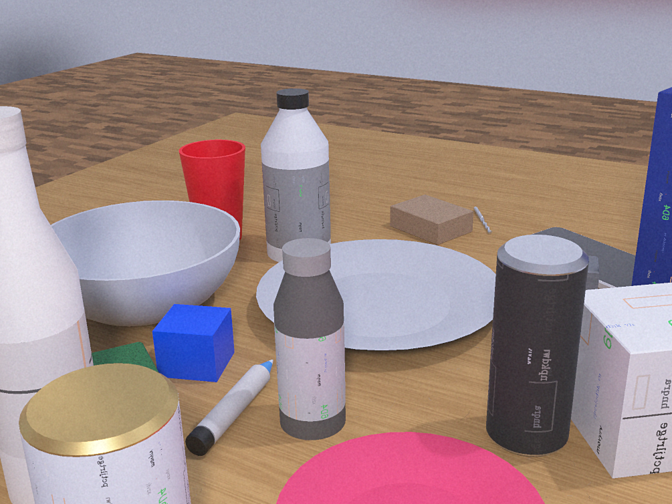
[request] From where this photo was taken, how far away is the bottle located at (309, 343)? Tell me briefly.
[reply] Approximately 50.8 cm.
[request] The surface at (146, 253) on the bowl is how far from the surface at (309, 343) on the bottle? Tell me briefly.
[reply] About 31.5 cm apart.
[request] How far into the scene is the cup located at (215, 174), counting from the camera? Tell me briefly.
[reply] 79.8 cm from the camera.
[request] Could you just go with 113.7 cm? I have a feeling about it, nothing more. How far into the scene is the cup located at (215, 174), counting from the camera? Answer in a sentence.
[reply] It's roughly 79.8 cm from the lens.
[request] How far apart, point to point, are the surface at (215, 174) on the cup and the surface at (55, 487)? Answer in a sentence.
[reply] My estimate is 46.7 cm.
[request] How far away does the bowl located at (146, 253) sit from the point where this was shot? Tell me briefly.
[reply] Looks like 77.2 cm.
